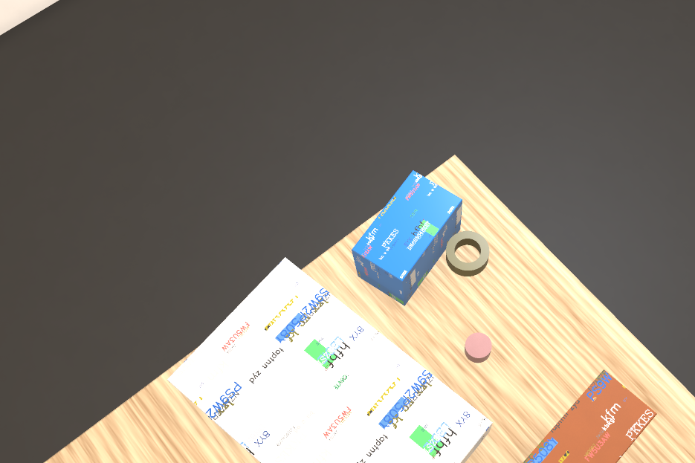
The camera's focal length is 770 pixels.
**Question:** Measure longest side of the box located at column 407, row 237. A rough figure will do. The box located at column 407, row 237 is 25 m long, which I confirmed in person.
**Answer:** Roughly 0.14 m. The 25 m figure must have the wrong number or unit.

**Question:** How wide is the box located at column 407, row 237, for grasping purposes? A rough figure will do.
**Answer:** 0.09 m

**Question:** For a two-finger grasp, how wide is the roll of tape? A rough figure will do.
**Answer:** 0.05 m

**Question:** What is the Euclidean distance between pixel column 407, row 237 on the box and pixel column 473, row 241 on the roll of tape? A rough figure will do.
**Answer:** 0.11 m

